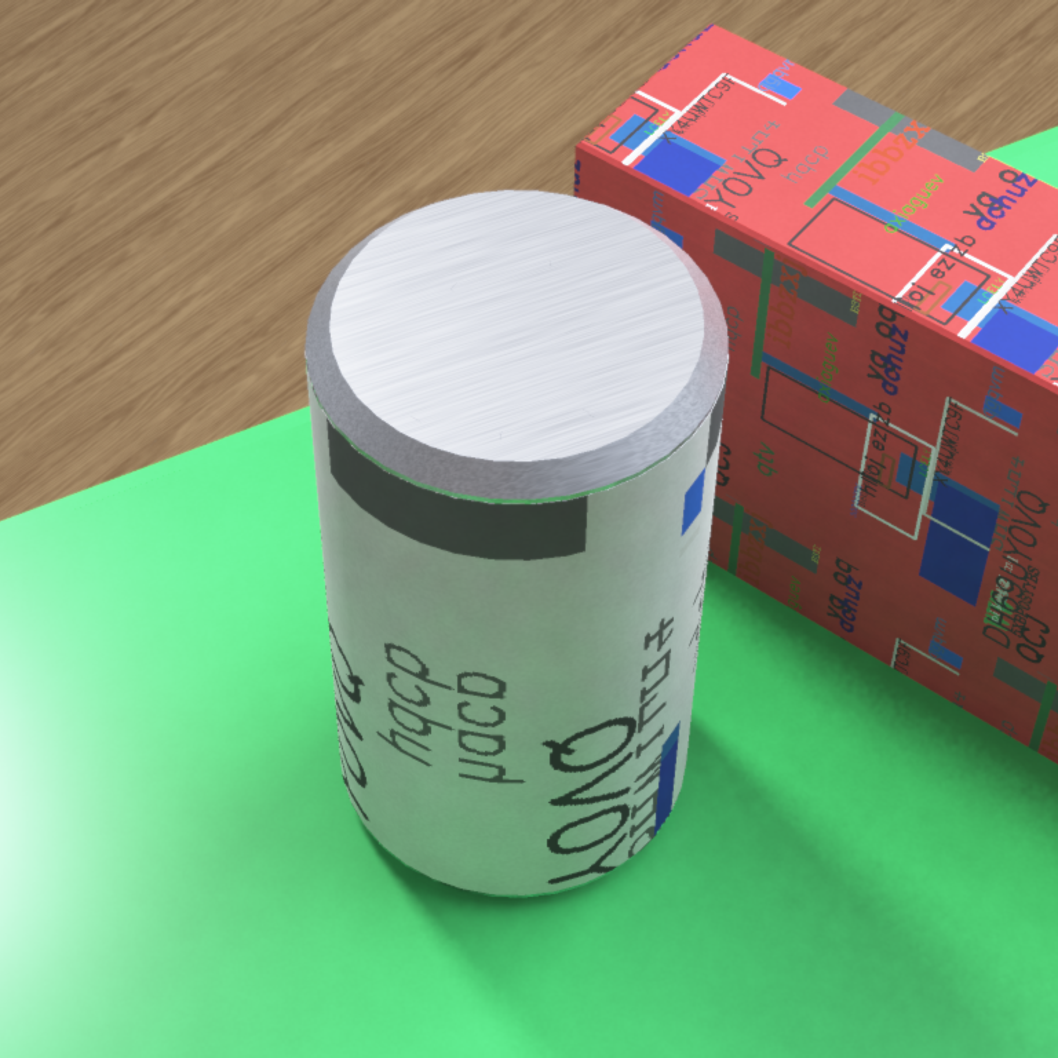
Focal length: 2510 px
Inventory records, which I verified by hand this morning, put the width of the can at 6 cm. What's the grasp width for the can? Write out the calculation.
Physical size = 6.0 cm (your figure)
Answer: 6.0 cm
